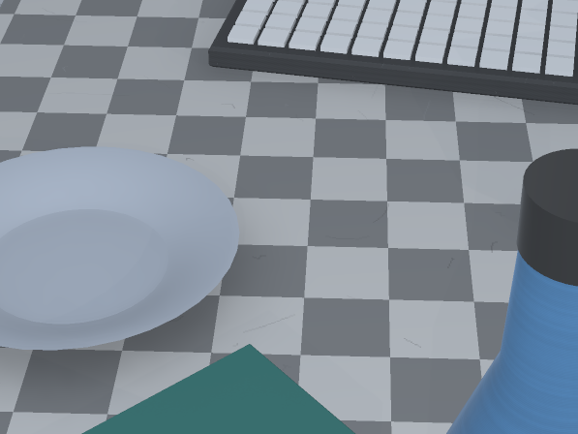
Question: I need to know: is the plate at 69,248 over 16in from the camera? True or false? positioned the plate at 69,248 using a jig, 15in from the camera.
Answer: False.

